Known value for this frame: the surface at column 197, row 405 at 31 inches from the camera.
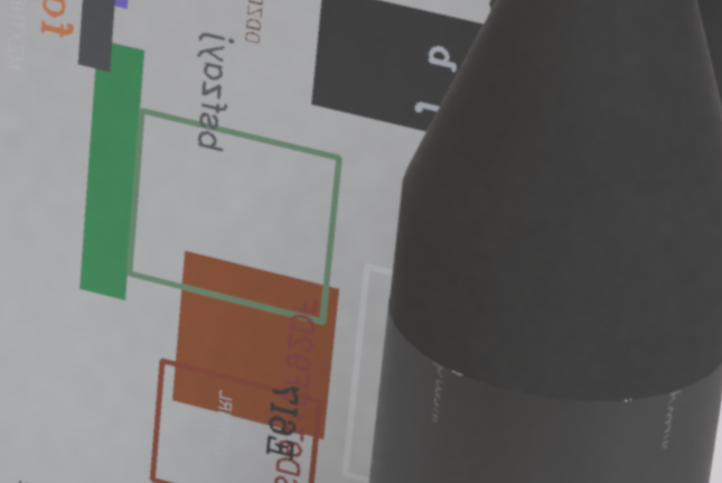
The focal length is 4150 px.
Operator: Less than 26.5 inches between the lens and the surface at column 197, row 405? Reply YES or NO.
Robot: NO
